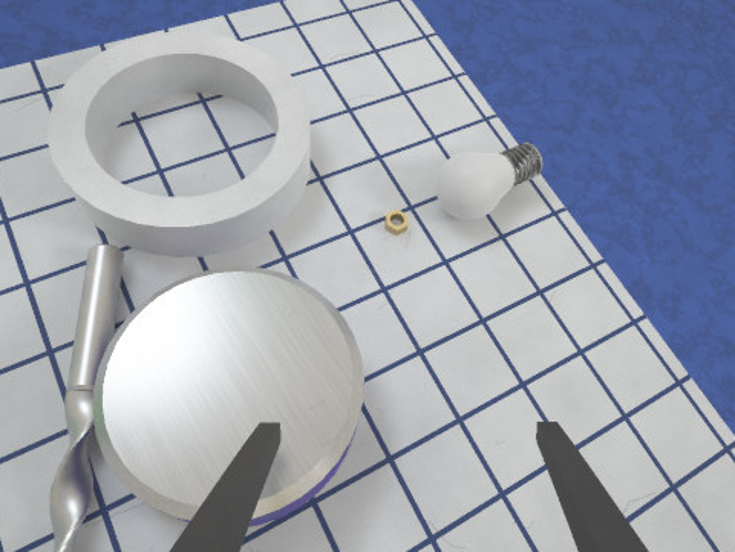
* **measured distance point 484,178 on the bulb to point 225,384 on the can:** 13 centimeters.
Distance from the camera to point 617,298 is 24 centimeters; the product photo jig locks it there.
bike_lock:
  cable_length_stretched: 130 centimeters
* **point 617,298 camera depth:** 24 centimeters.
